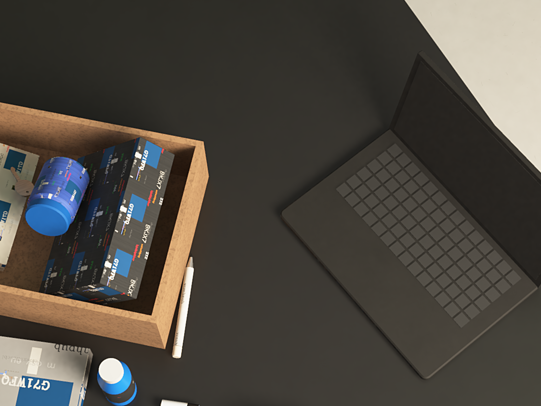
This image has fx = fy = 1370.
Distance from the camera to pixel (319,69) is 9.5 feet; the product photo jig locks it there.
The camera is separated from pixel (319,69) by 9.5 feet.
